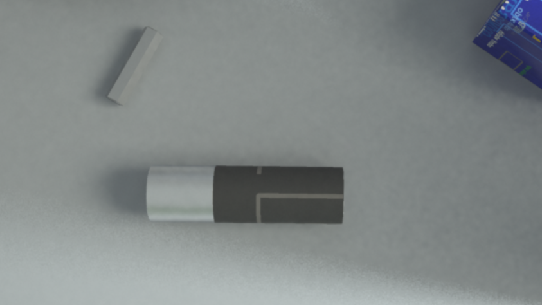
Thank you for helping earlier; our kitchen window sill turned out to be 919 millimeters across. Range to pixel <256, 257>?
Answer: approximately 302 millimeters
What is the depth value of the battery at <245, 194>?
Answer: approximately 284 millimeters
